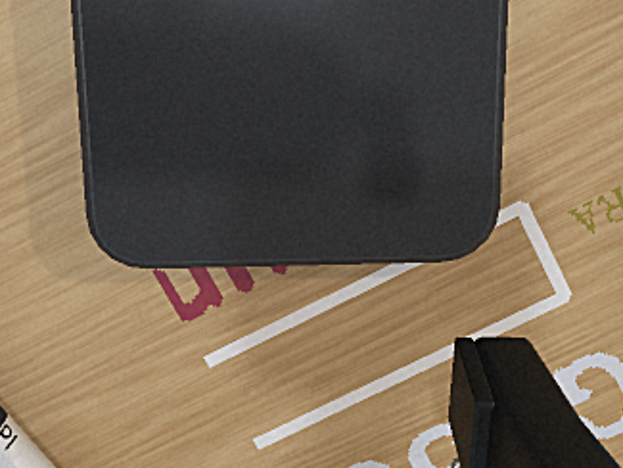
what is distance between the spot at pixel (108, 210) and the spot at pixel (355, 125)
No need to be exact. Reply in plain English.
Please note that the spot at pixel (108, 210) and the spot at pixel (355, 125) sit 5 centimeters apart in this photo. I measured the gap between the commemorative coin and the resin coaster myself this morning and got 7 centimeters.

It comes to 5 centimeters.

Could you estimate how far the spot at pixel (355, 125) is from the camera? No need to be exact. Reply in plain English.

19 centimeters from the camera.

